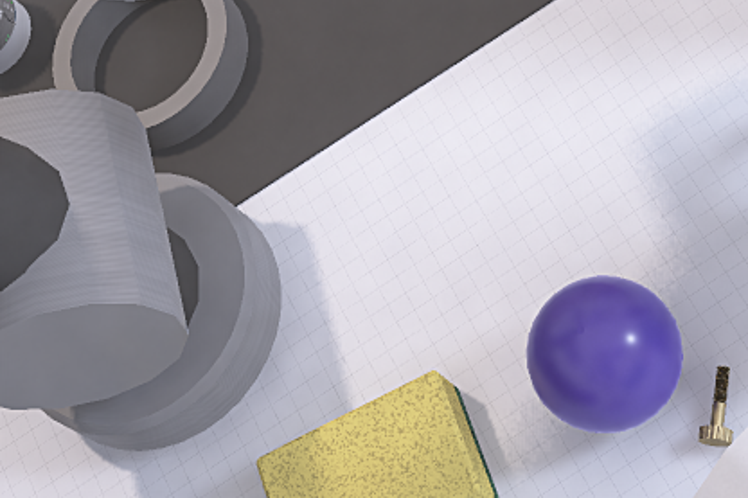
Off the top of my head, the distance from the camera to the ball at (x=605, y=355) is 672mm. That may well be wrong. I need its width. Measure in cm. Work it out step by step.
Depth ≈ 90.8 cm
Edge pixels: (549, 409), (659, 300)
Apparent size = √((659 - 549)² + (409 - 300)²) = 155 px
Focal length ≈ 2170 px
True size = depth × apparent size / focal length = 90.8 × 155 / 2170 = 6.5 cm
